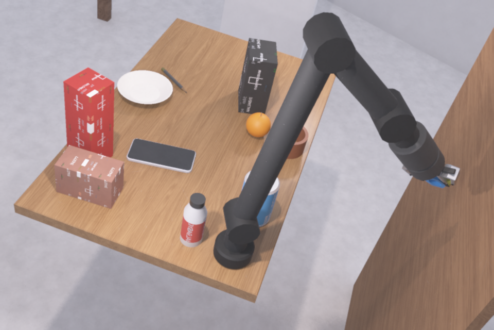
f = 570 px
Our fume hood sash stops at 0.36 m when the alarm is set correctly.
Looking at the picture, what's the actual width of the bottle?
It's about 0.045 m across.
